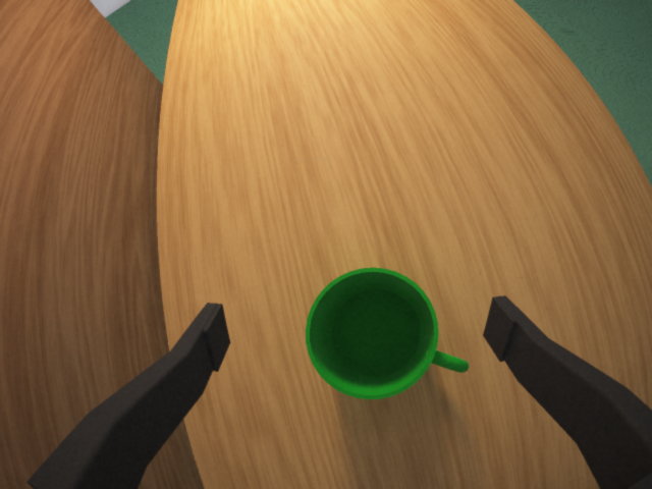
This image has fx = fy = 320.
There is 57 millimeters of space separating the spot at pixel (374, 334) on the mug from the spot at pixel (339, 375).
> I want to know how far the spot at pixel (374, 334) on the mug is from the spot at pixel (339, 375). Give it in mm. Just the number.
57
